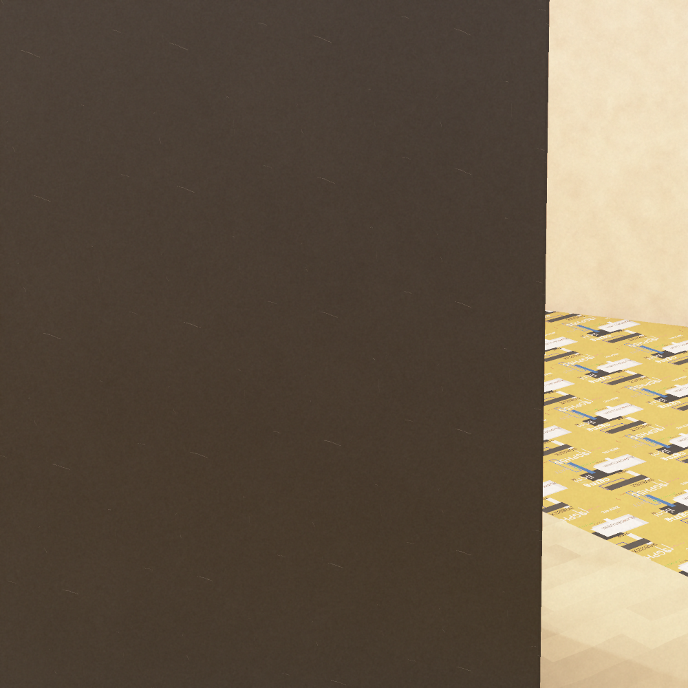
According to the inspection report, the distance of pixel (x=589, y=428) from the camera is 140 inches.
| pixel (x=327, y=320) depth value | 41.9 inches |
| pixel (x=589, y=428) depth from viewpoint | 140 inches |
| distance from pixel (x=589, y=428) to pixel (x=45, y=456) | 101.7 inches |
